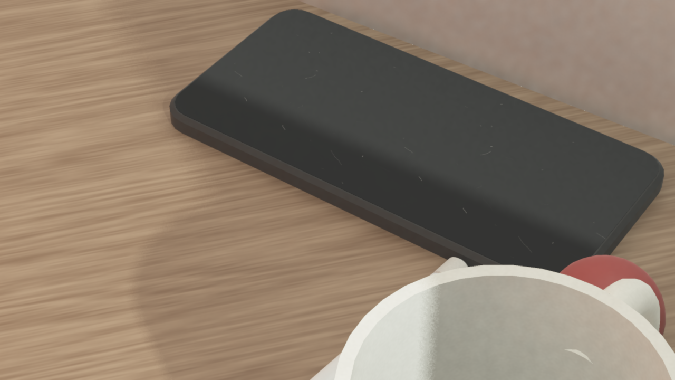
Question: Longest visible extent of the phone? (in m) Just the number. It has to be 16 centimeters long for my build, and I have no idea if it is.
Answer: 0.155

